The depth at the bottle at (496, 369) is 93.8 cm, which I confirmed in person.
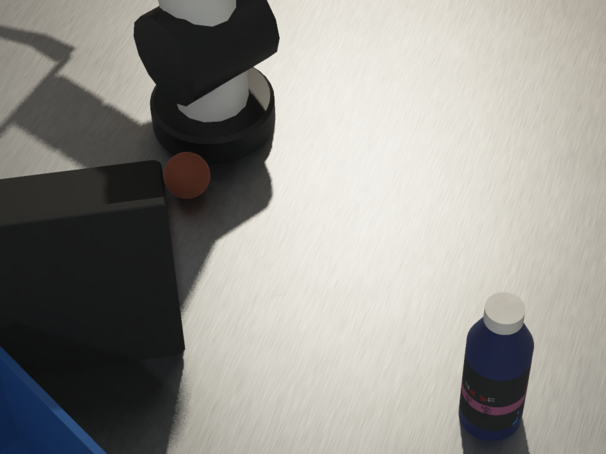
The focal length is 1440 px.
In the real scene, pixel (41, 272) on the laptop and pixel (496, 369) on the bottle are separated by 30.5 cm, point to point.
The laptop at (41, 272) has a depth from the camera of 94.3 cm.
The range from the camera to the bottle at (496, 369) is 93.8 cm.
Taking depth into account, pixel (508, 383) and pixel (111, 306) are 27.5 cm apart.
